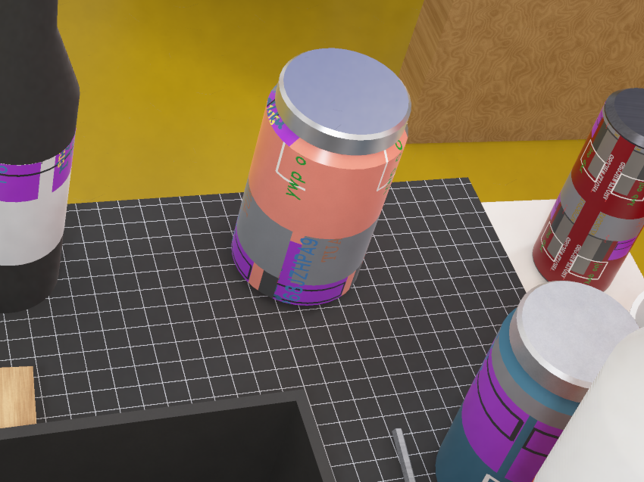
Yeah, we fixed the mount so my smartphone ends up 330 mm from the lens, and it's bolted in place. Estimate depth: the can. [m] 0.722
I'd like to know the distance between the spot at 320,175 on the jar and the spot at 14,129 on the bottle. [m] 0.159
